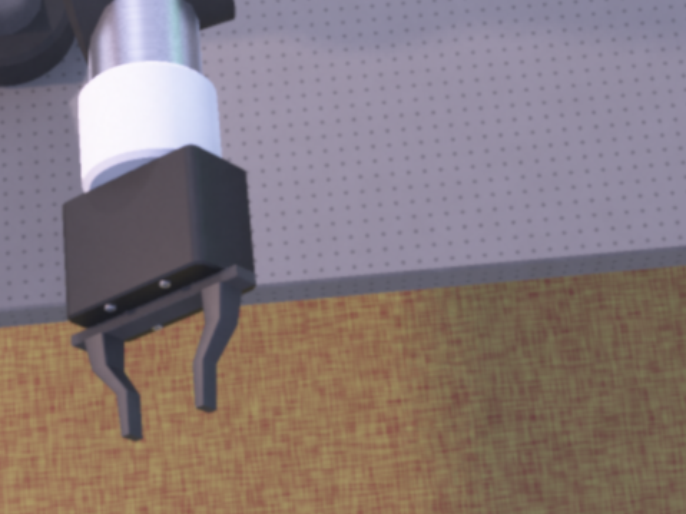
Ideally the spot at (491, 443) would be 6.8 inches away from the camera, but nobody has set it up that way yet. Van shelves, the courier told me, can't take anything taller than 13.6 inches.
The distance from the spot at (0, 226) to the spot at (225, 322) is 16 inches.
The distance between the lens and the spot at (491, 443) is 84 inches.
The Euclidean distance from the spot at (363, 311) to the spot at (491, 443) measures 7.5 inches.
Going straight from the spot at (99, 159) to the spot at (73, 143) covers 14.3 inches.
